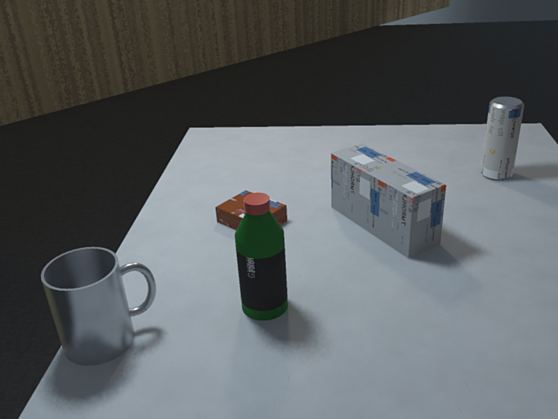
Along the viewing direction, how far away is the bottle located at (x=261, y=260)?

approx. 67.8 cm

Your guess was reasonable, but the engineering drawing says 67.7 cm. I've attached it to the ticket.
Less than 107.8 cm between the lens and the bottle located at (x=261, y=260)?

yes

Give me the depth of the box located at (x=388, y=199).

approx. 81.8 cm

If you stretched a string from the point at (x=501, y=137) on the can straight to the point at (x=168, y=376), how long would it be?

approx. 65.5 cm

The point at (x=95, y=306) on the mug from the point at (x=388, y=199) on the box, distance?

approx. 41.3 cm

